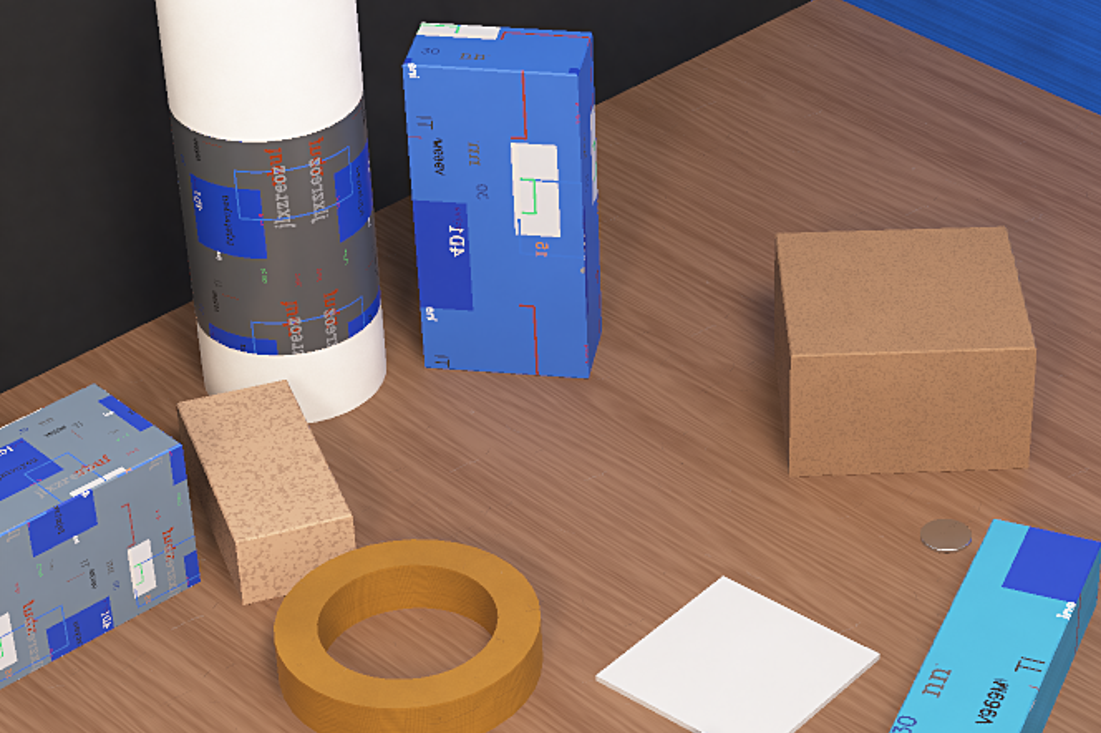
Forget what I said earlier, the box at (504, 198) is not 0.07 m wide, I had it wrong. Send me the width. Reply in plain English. Width-wise, the box at (504, 198) comes in at 0.09 m.
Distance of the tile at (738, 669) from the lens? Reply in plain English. Seen from the camera, the tile at (738, 669) lies at a depth of 1.25 m.
